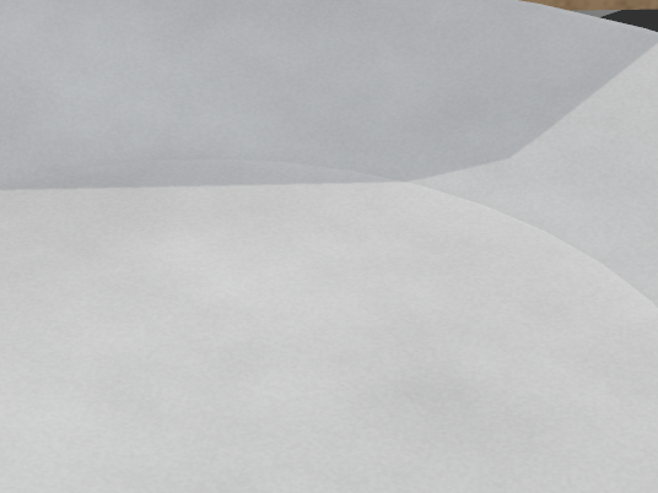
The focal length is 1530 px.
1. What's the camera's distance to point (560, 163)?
approx. 28.2 centimetres
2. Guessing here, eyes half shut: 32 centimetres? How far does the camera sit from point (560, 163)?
approx. 28.2 centimetres
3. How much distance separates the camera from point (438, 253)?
approx. 26.2 centimetres
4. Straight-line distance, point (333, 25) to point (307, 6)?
approx. 0.8 centimetres
